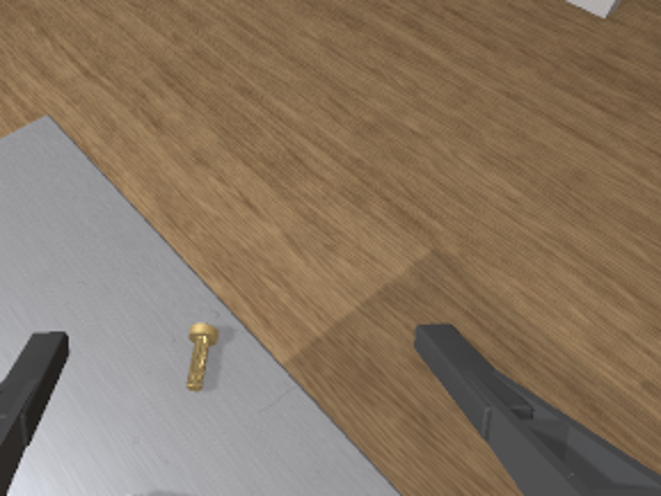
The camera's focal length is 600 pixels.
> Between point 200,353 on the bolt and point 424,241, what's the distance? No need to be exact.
approximately 109 centimeters
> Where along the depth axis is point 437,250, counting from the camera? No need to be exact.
approximately 134 centimeters
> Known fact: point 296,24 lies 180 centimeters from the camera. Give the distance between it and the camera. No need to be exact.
180 centimeters
